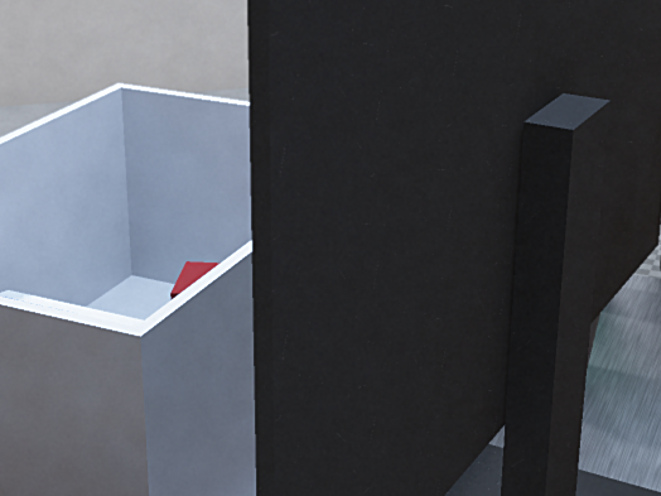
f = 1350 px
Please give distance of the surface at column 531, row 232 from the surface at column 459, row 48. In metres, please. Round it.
Approximately 0.14 m.

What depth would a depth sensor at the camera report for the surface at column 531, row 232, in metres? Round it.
Approximately 0.67 m.

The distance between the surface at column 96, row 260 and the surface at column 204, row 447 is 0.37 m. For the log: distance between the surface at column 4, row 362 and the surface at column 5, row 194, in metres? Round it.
Approximately 0.27 m.

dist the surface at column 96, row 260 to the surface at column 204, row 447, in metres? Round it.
0.37 m.

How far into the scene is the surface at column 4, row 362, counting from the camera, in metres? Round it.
Approximately 0.74 m.

